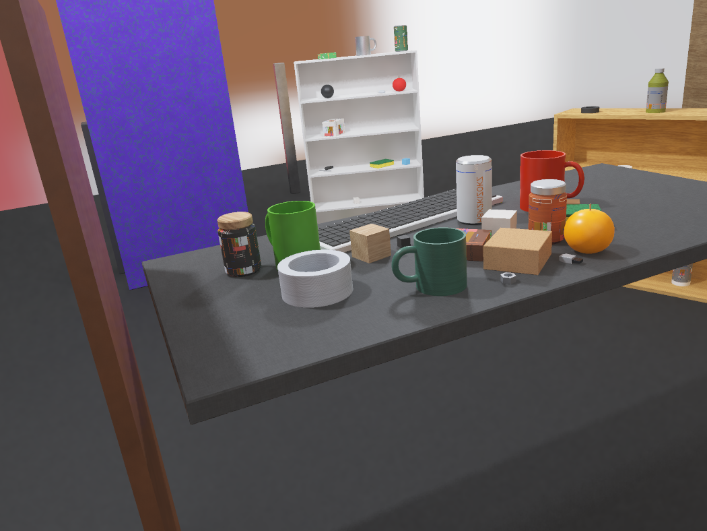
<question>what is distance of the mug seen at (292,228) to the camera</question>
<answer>907mm.</answer>
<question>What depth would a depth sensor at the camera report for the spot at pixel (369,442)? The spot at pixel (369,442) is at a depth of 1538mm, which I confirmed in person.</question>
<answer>1538mm.</answer>
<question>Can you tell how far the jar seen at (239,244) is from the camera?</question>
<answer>920mm.</answer>
